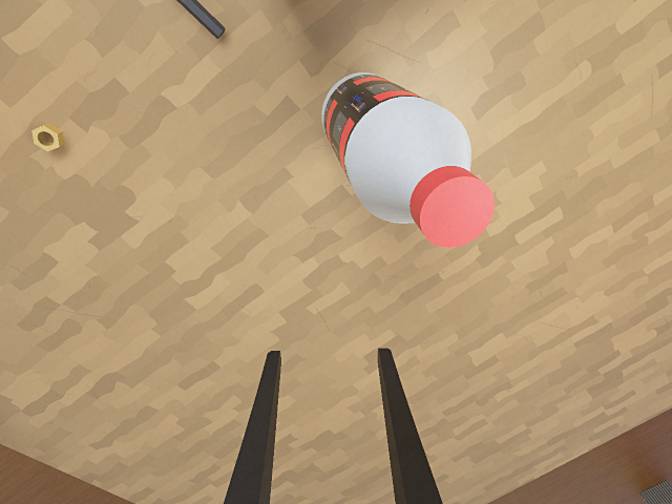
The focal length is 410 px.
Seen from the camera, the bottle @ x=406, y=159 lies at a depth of 17 centimeters.
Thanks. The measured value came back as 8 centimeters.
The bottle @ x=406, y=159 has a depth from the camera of 8 centimeters.
